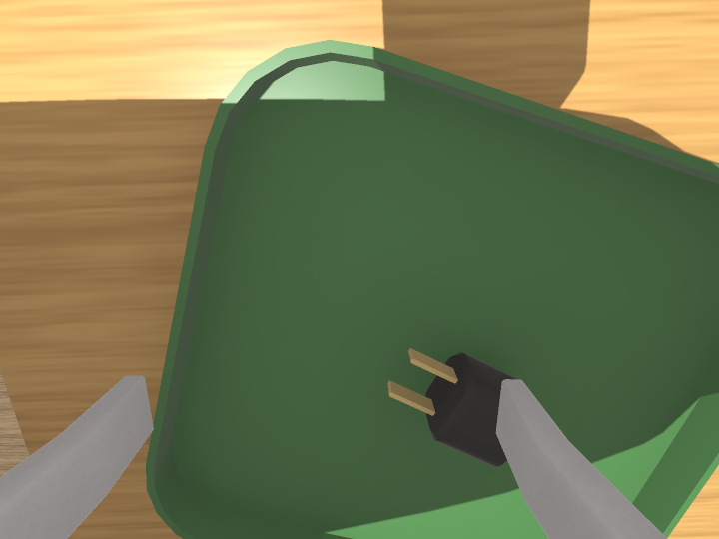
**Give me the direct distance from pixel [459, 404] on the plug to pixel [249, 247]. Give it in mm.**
approx 76 mm

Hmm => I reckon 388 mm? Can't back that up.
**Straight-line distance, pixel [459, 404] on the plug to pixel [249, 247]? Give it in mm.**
I'd say 76 mm.

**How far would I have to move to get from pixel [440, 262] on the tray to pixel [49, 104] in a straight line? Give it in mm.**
Roughly 118 mm in a straight line.

